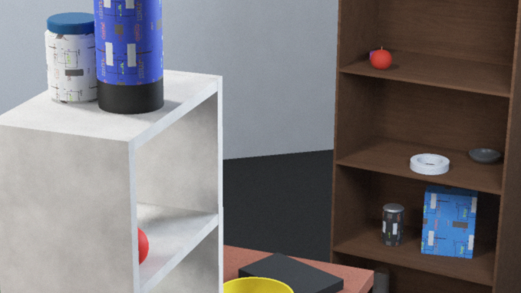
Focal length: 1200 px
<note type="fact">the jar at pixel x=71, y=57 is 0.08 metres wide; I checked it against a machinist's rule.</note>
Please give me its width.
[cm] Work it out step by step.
Physical span = 8.0 cm (as stated)
Answer: 8.0 cm
